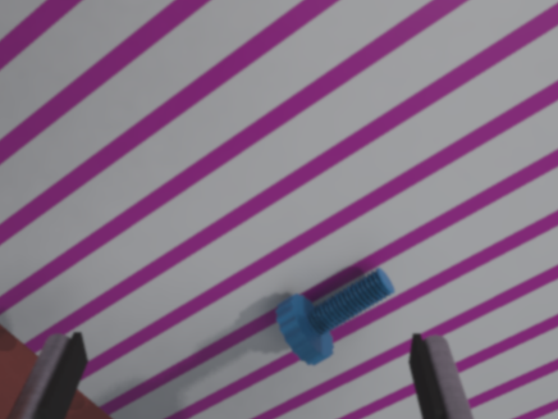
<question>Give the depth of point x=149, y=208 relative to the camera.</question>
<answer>19.3cm</answer>
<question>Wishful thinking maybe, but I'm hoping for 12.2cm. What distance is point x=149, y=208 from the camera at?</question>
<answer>19.3cm</answer>
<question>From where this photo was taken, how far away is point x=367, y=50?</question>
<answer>16.8cm</answer>
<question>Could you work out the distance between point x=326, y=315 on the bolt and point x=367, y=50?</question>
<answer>8.3cm</answer>
